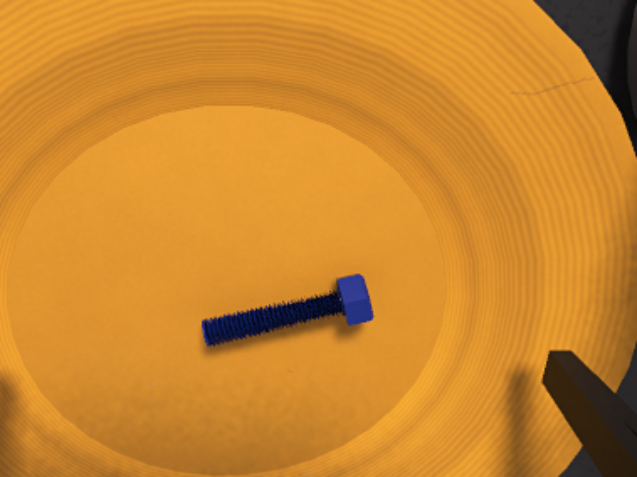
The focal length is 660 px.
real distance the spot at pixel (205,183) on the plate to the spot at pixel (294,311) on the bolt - 0.032 m
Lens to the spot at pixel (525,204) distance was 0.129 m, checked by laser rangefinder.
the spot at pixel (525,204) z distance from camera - 0.129 m
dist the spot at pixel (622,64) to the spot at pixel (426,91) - 0.042 m
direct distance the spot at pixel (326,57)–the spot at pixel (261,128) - 0.019 m
